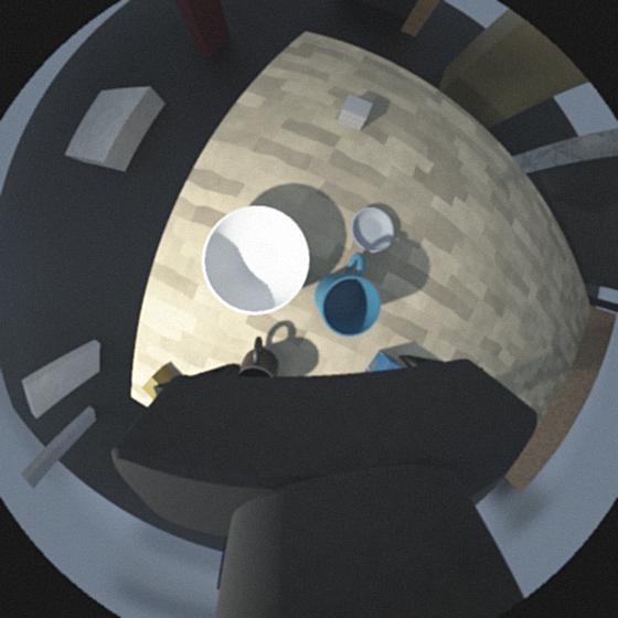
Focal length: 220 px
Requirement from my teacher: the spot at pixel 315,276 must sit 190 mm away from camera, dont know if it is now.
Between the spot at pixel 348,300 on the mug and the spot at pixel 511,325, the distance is 502 mm.
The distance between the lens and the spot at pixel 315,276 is 385 mm.
